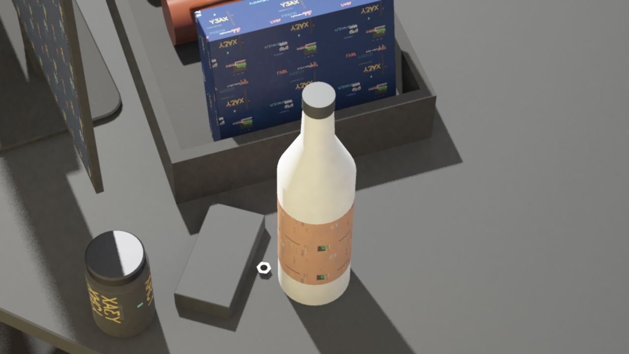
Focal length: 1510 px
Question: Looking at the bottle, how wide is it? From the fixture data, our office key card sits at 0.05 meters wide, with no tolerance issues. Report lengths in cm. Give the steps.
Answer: Depth ≈ 145.0 cm
Edges: (277, 193), (354, 193)
Apparent span = 354 - 277 = 77 px
True span = depth · apparent span / focal length = 145.0 · 77 / 1510 = 7.4 cm
